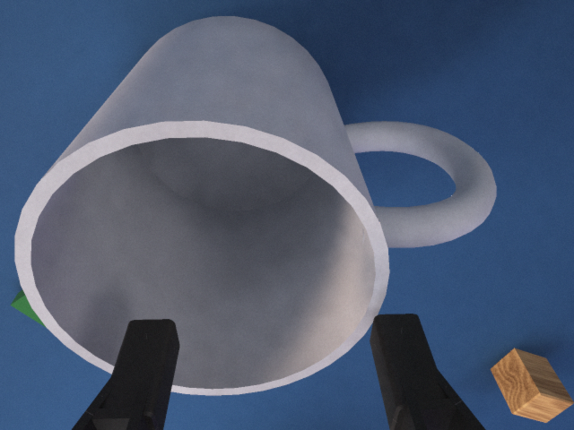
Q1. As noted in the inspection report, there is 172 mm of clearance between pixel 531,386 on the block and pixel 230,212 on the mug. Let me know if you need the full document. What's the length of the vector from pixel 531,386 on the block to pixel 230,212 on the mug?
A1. 172 mm.

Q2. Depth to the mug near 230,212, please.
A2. 168 mm.

